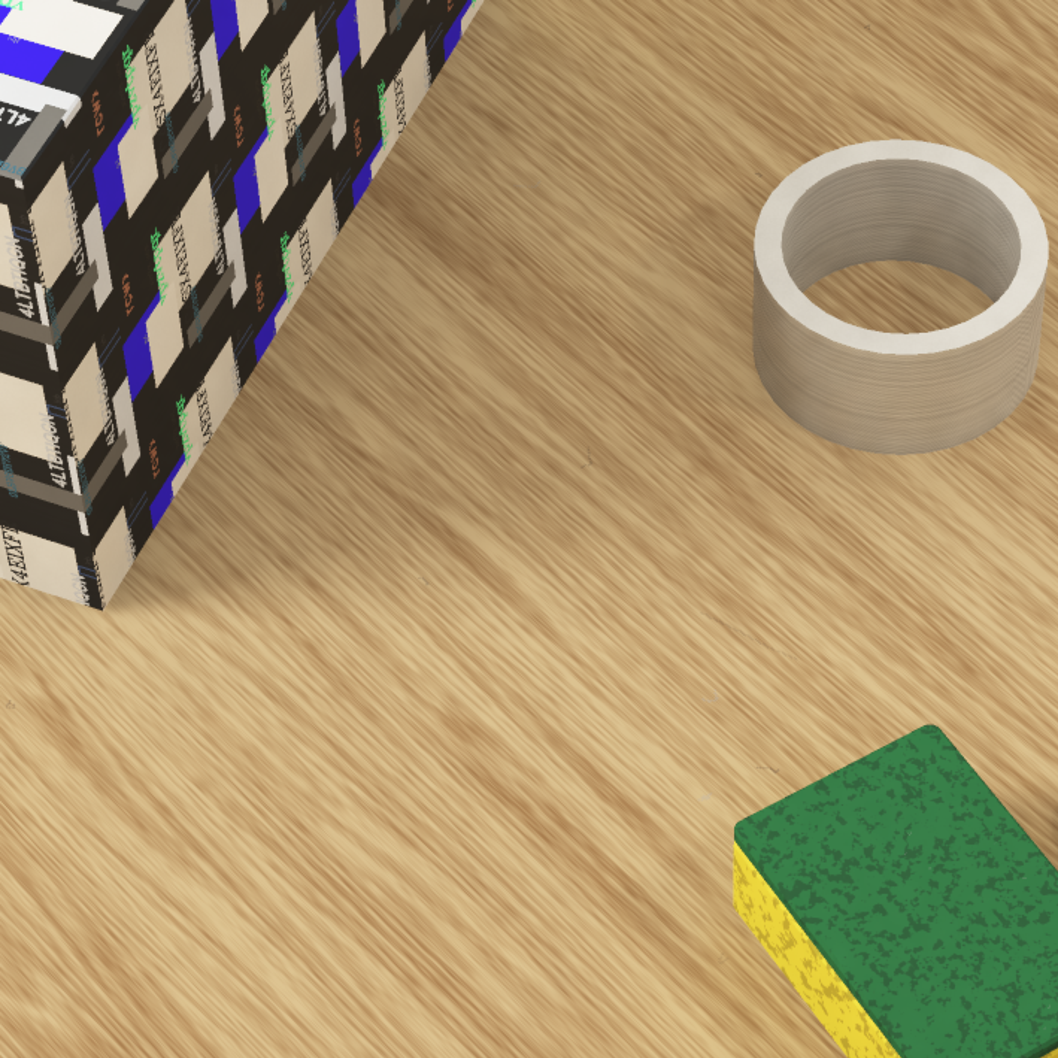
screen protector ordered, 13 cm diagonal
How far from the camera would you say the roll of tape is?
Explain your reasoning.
Physical span ≈ 9.1 cm
Edges: (754, 294), (1044, 300)
Span in the image = √((1044 − 754)² + (300 − 294)²) = 290 px
Focal length ≈ 4000 px
Distance from the camera = focal length × physical span ÷ span in the image = 4000 × 9.1 ÷ 290 = 125.5 cm
